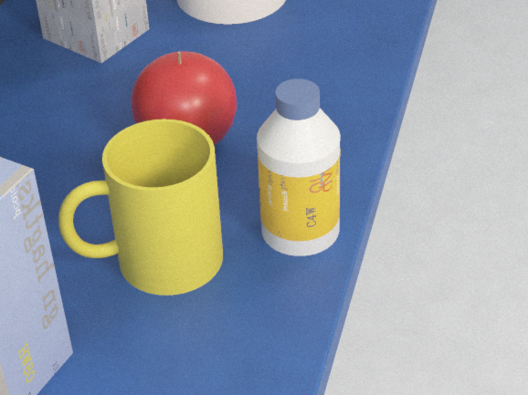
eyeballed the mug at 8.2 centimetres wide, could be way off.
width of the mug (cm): 10.9
